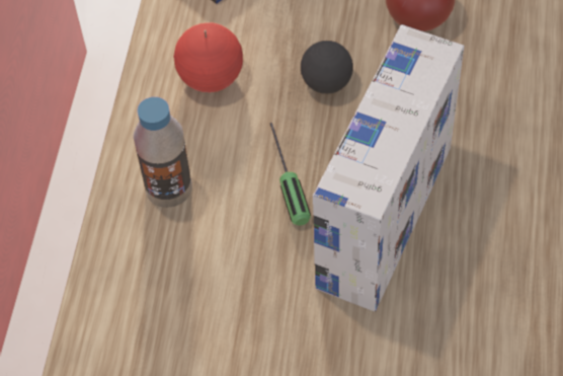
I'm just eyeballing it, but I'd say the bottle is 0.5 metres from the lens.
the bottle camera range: 1.2 metres
